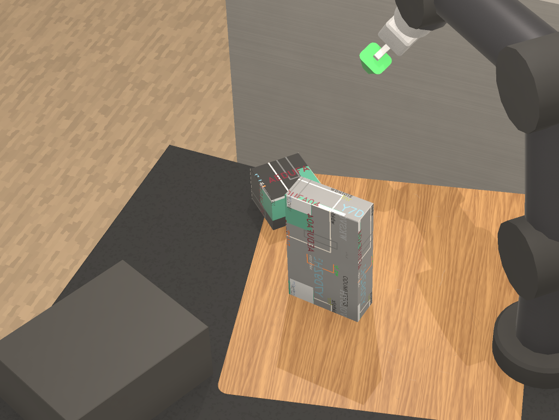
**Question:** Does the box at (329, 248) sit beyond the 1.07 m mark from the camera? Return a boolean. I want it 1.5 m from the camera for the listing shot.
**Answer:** true

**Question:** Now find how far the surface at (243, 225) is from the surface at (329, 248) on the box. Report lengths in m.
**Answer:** approx. 0.22 m

